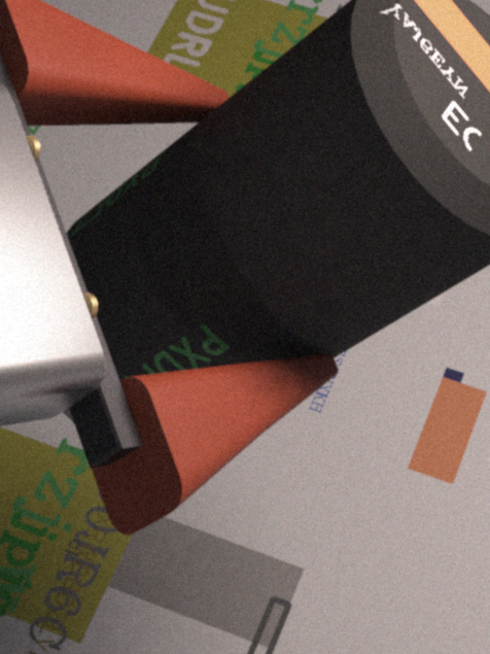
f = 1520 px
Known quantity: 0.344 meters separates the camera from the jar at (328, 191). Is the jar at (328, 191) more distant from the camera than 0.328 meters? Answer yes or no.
yes

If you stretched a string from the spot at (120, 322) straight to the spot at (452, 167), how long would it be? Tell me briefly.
0.105 meters

